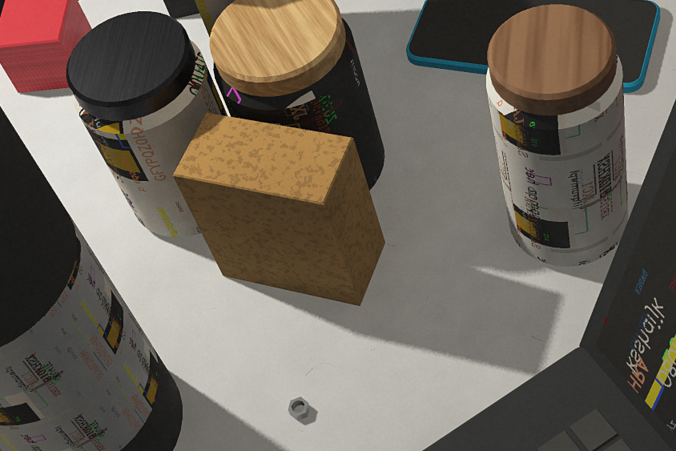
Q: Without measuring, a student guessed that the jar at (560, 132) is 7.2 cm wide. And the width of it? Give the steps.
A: Depth ≈ 60.4 cm
Endpoints: (495, 138), (624, 132)
Apparent size = √((624 − 495)² + (138 − 132)²) = 129 px
Focal length ≈ 1260 px
Actual size = depth × apparent size ÷ focal length = 60.4 × 129 ÷ 1260 = 6.2 cm
